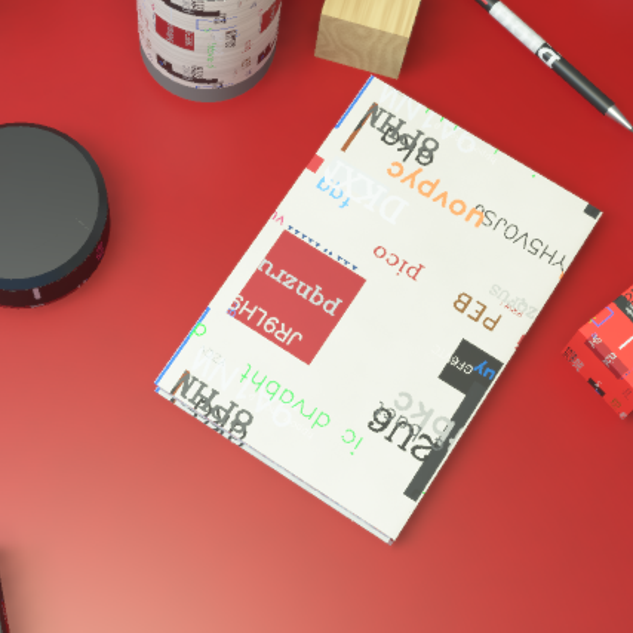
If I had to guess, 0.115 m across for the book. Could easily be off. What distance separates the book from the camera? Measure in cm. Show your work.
True span ≈ 12.9 cm
Edges: (264, 227), (495, 378)
Span in pixels = √((495 − 264)² + (378 − 227)²) = 276 px
Focal length ≈ 1550 px
Depth = focal length × true span ÷ span in pixels = 1550 × 12.9 ÷ 276 = 72.4 cm
